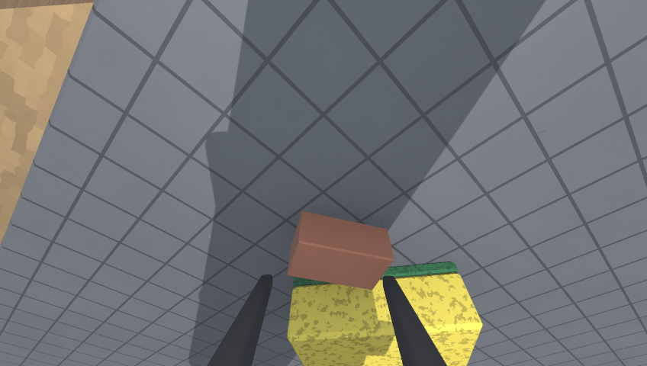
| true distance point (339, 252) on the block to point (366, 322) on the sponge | 4.1 cm |
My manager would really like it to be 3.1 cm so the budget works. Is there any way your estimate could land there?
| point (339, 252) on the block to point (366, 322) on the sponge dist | 4.1 cm |
